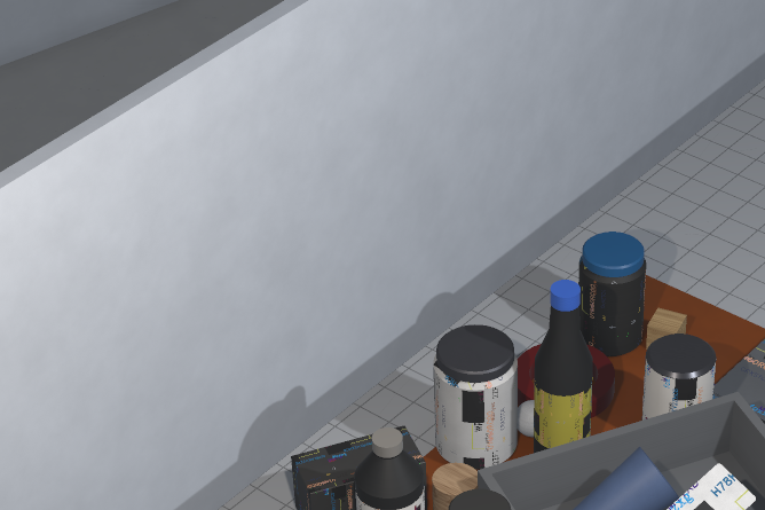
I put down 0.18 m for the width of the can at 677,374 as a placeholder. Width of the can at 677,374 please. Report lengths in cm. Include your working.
Distance from the camera ≈ 224.0 cm
Opposite edges: (645, 377), (714, 377)
Size in the image = 714 - 645 = 69 px
Focal length ≈ 2140 px
Physical size = distance from the camera * size in the image / focal length = 224.0 * 69 / 2140 = 7.2 cm
